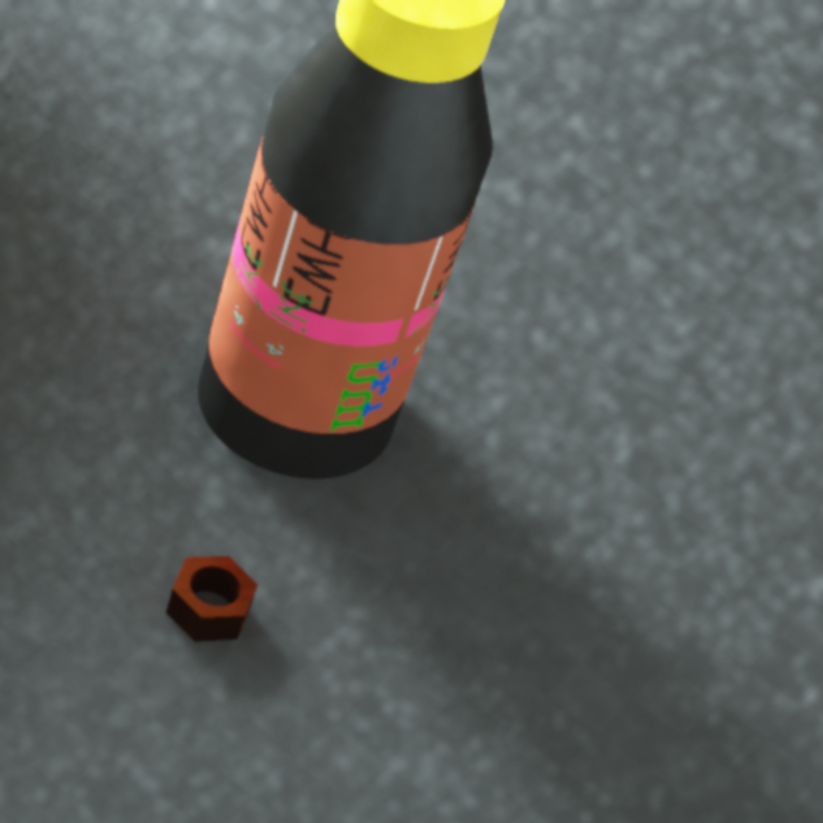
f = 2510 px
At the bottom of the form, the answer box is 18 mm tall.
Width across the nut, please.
17 mm

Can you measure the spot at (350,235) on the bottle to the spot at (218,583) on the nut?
78 mm

